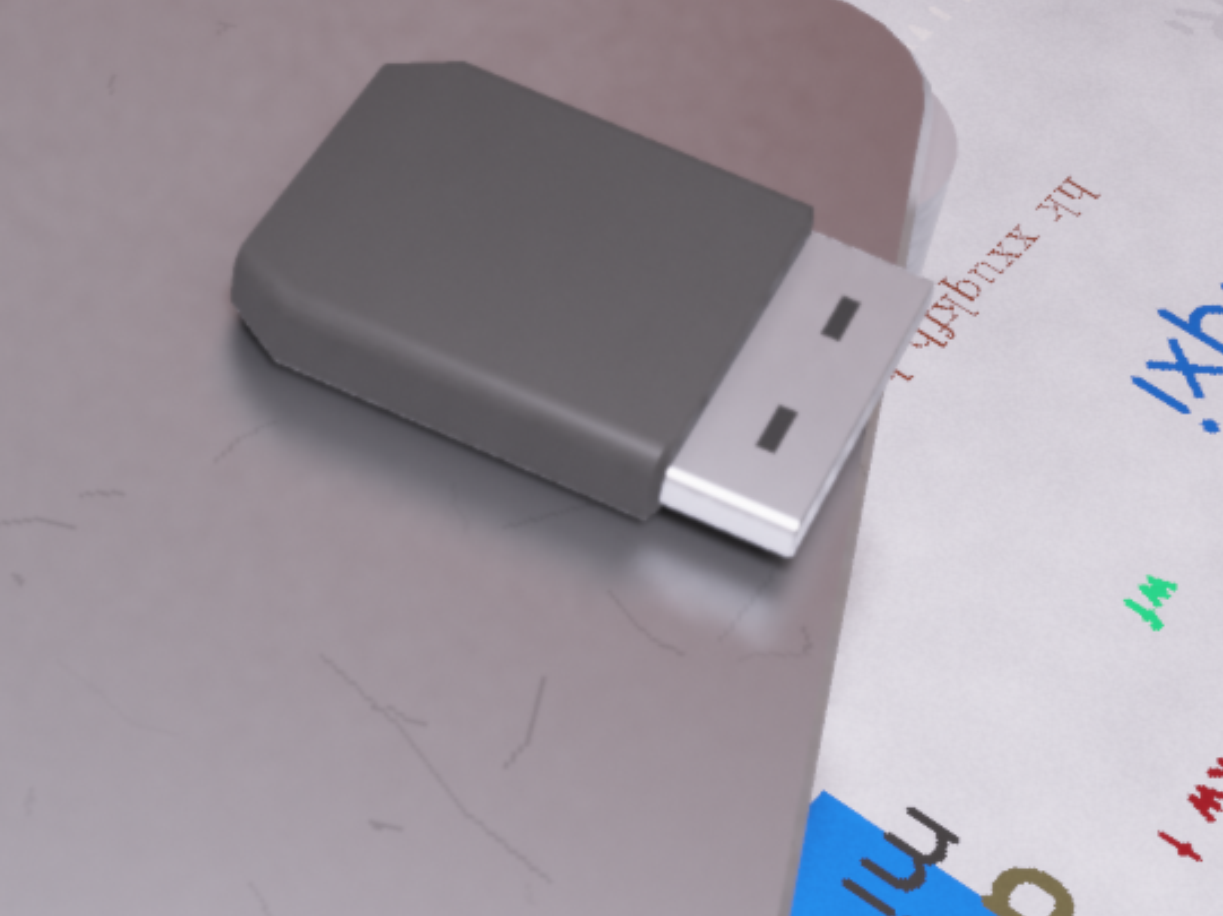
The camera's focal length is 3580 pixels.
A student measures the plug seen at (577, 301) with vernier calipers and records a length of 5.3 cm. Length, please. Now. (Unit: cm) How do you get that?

True size = 5.3 cm (from the question)
So the length is 5.3 cm.
